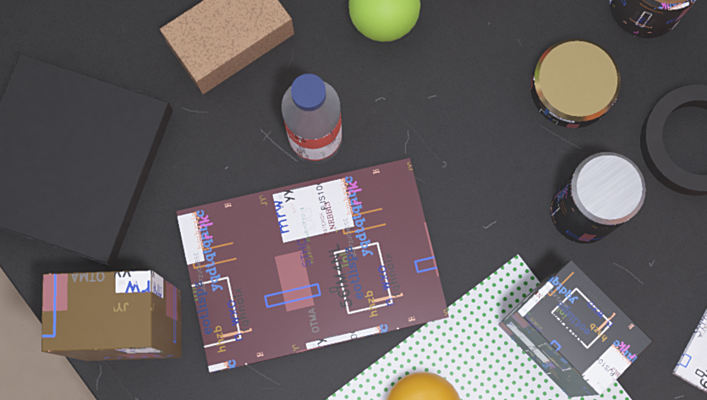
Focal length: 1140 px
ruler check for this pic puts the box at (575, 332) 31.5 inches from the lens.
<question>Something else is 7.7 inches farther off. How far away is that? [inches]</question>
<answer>39.2 inches</answer>
